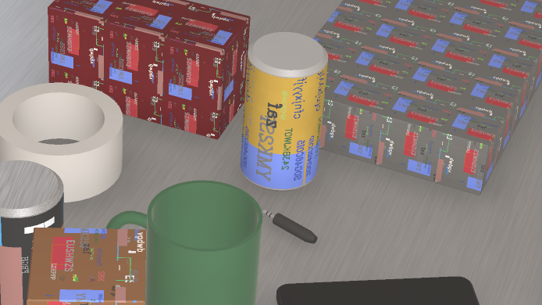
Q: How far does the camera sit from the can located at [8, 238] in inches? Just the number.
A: 46.8
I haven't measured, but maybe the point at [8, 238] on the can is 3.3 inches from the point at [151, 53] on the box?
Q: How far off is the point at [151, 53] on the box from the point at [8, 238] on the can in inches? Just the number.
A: 12.1
